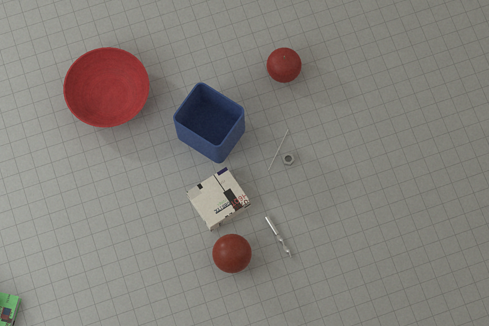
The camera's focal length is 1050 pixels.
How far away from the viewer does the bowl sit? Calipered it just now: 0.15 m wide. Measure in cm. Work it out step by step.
Actual size = 15.0 cm (given)
Edge pixels: (63, 87), (149, 87)
Size in the image = 149 − 63 = 86 px
Depth = focal length × actual size ÷ size in the image = 1050 × 15.0 ÷ 86 = 183.1 cm
